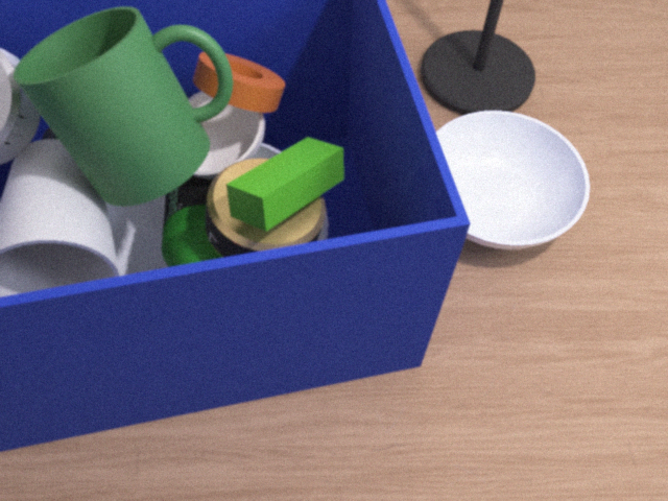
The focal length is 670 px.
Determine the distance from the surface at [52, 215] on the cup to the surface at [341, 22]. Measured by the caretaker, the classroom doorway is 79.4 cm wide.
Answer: ~28.4 cm
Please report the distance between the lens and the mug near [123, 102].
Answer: Approximately 39.7 cm.
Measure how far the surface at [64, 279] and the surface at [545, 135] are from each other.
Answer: I get 44.9 cm.
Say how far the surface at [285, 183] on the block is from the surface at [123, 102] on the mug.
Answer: Somewhere around 10.9 cm.
